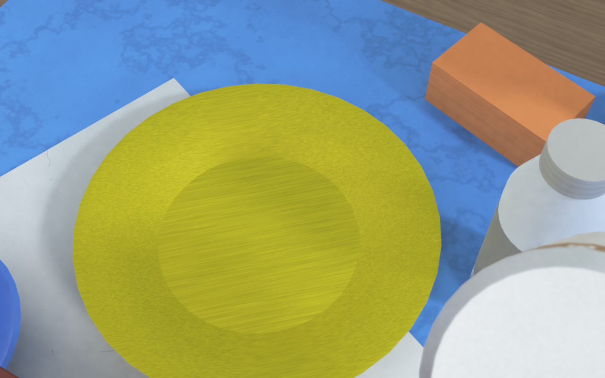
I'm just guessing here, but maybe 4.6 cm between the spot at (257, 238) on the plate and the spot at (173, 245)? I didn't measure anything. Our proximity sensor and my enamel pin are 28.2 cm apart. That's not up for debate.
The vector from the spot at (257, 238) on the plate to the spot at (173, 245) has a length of 4.5 cm.
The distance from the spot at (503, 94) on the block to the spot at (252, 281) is 17.4 cm.
